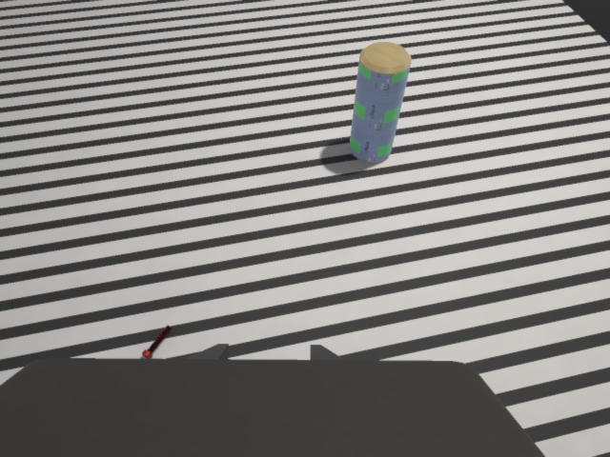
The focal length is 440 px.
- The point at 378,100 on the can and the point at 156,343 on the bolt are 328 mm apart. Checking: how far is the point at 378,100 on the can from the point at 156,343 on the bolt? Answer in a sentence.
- A string stretched from the point at 378,100 on the can to the point at 156,343 on the bolt would measure 328 mm.
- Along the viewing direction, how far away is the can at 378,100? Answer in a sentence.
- In camera coordinates, the can at 378,100 has a depth of 464 mm.
